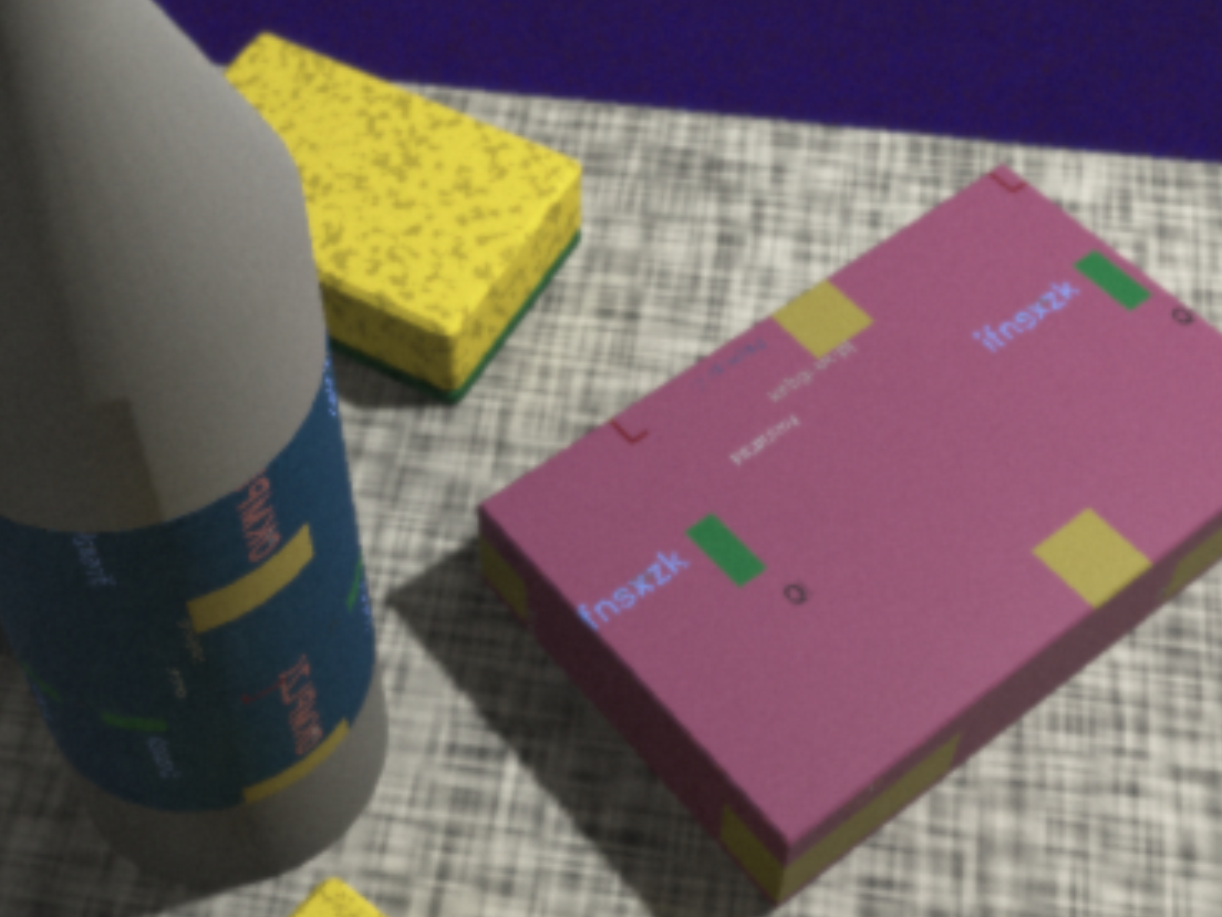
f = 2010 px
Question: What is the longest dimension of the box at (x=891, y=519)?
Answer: 180 mm.

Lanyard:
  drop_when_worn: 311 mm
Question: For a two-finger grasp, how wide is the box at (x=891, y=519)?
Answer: 113 mm.

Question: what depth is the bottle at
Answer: 304 mm.

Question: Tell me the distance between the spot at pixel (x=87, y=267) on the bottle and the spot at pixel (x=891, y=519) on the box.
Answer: 236 mm.

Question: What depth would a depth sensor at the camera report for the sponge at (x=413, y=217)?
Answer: 541 mm.

